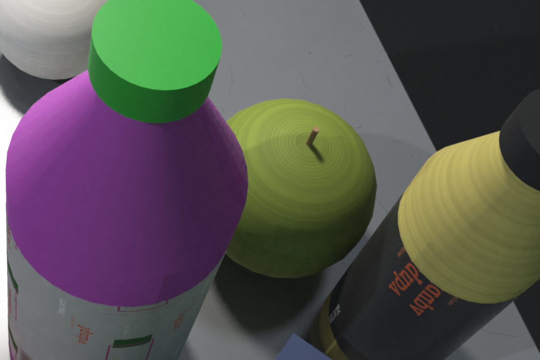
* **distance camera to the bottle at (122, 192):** 22.2 cm
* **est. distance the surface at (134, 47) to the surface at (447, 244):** 13.2 cm
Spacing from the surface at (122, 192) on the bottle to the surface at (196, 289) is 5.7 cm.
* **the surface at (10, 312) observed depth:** 32.2 cm
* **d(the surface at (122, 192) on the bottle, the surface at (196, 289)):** 5.7 cm
